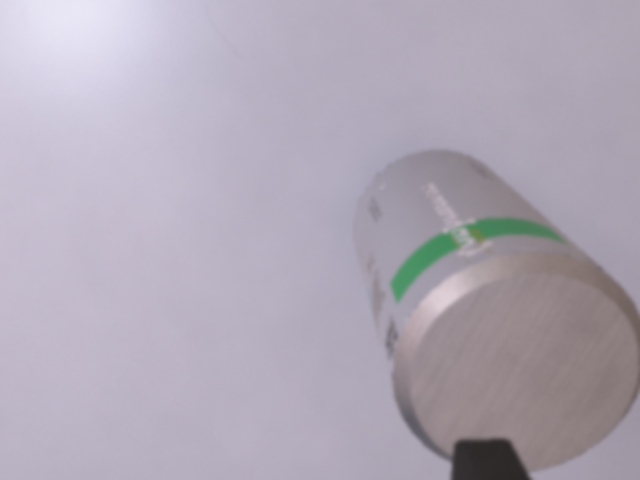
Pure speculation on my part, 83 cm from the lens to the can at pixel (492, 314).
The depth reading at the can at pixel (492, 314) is 18 cm.
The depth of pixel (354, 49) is 27 cm.
